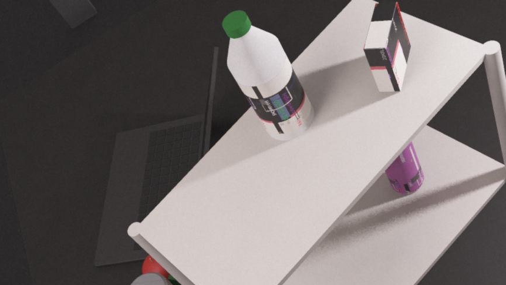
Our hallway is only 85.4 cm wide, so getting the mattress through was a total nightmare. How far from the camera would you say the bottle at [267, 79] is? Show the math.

Actual span ~ 6.4 cm
Edges: (240, 87), (289, 61)
Span in pixels = sqrt((289 - 240)**2 + (87 - 61)**2) = 55 px
Focal length ~ 740 px
Distance = focal length * actual span / span in pixels = 740 * 6.4 / 55 = 86.1 cm
